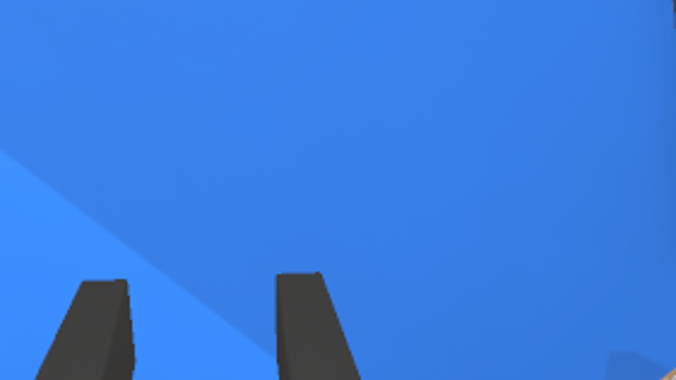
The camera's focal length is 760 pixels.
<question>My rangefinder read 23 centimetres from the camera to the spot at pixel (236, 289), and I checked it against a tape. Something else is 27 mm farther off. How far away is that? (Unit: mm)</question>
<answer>257</answer>
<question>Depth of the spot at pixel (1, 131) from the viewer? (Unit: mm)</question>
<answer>200</answer>
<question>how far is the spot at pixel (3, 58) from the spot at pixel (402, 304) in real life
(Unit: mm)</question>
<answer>138</answer>
